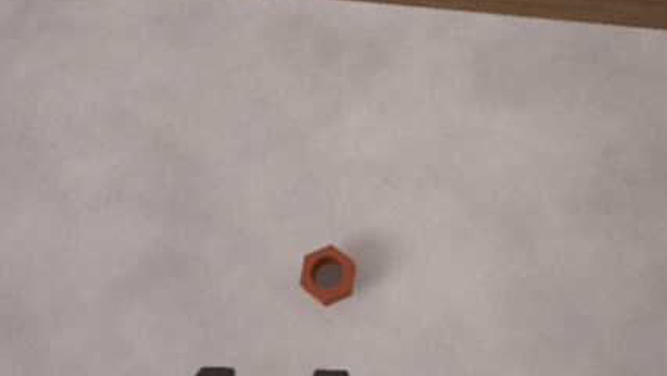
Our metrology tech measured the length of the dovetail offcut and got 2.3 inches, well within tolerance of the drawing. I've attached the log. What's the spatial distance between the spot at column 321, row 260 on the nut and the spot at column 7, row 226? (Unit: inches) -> 7.4
